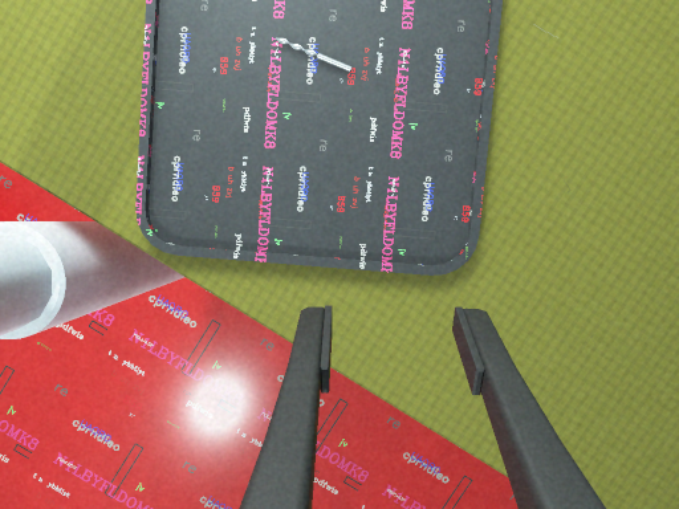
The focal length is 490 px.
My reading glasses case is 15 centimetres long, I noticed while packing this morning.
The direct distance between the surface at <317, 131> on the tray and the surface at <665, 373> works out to 33.8 centimetres.
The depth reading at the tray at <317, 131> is 38 centimetres.
